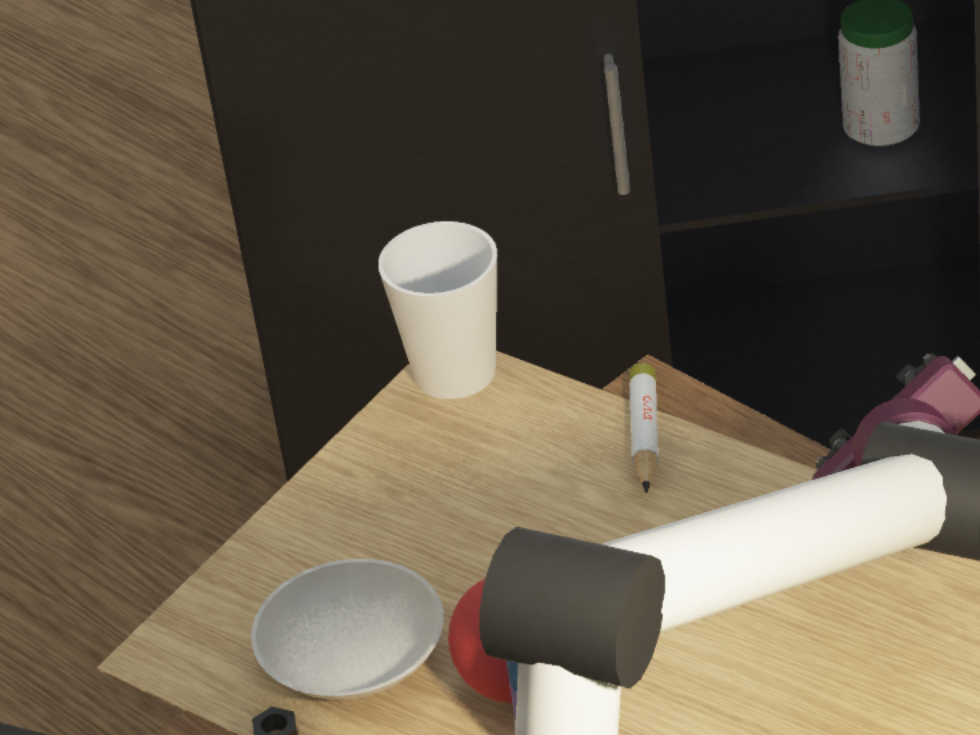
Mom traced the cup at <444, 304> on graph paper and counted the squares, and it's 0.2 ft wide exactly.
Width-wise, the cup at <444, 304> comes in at 0.2 ft.
